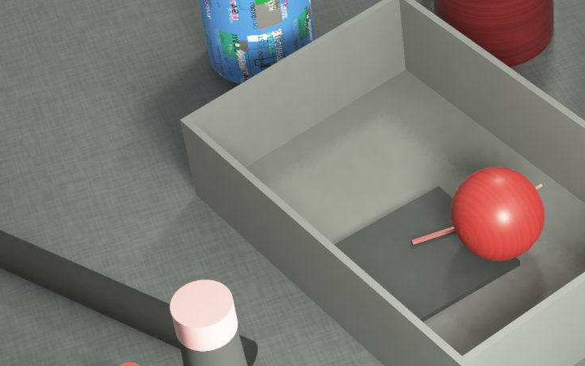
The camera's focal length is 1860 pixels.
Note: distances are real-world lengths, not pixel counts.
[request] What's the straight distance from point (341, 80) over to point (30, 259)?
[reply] About 1 foot.
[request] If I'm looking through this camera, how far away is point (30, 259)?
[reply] About 4 feet.
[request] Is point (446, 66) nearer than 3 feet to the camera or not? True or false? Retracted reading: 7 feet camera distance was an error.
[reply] False.
